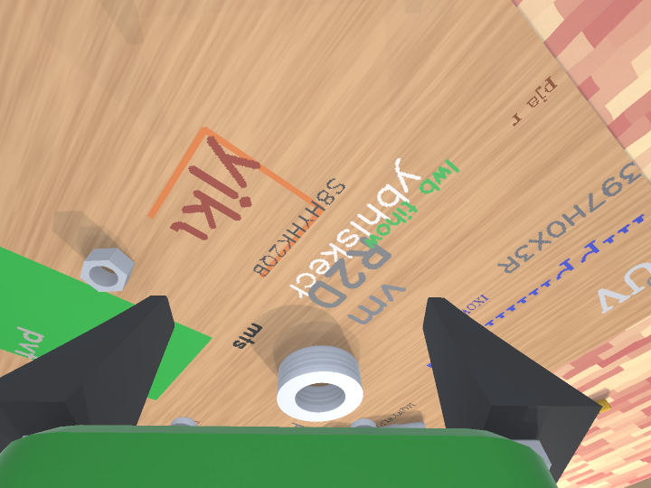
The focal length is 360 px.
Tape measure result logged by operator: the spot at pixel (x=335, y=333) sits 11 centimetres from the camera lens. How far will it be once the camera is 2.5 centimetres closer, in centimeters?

8.5

